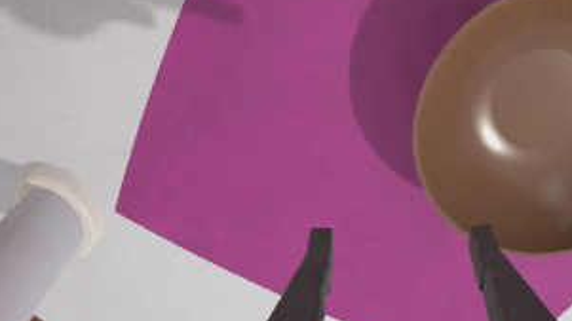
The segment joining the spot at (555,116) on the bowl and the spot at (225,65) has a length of 23.2 cm.
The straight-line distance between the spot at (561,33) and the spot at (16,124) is 44.4 cm.
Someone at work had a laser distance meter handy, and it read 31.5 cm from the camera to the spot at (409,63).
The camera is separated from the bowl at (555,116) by 30.6 cm.
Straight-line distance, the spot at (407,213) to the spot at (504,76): 13.2 cm.
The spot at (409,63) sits 31.5 cm from the camera.
